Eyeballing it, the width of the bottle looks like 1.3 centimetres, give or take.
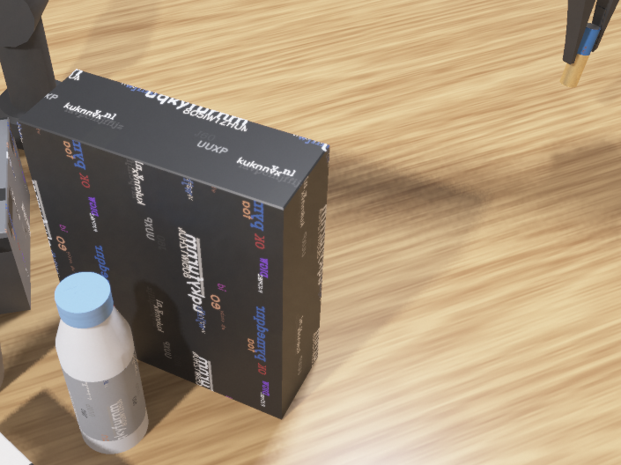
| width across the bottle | 4.2 centimetres. |
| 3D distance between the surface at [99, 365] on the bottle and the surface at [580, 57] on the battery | 45.4 centimetres. |
